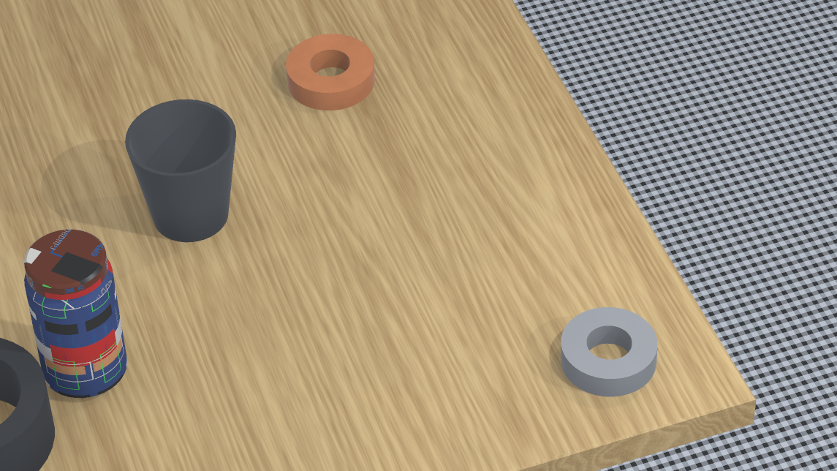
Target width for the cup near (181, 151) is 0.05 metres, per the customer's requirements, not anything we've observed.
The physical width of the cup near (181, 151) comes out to 0.07 metres.
